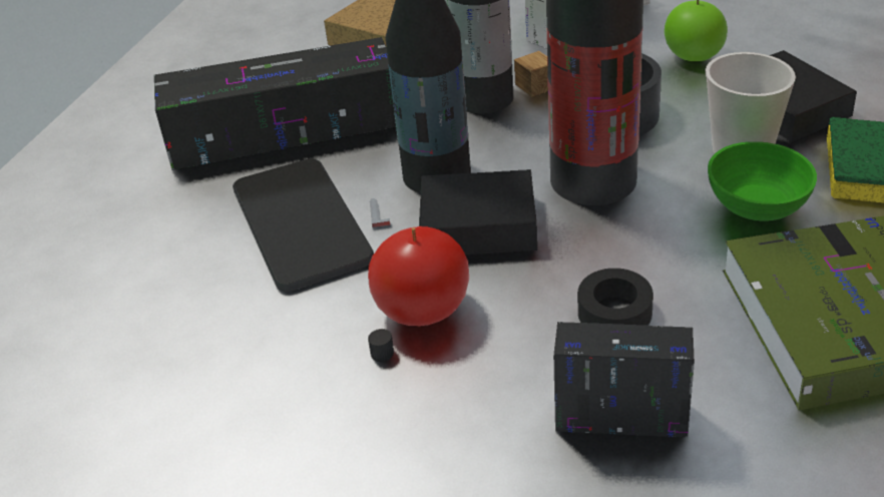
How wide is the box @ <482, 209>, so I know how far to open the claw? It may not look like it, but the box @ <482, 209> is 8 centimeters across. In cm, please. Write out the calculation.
Real size = 8.0 cm, as given
Answer: 8.0 cm
